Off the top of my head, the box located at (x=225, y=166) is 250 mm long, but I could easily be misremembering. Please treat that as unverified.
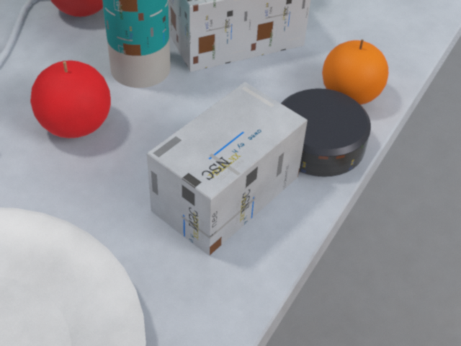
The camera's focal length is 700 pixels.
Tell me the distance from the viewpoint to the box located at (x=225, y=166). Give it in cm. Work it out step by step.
Physical size ≈ 13.6 cm
Edge pixels: (162, 218), (287, 107)
Apparent size = √((287 - 162)² + (218 - 107)²) = 167 px
Distance = focal length × physical size / apparent size = 700 × 13.6 / 167 = 57.0 cm
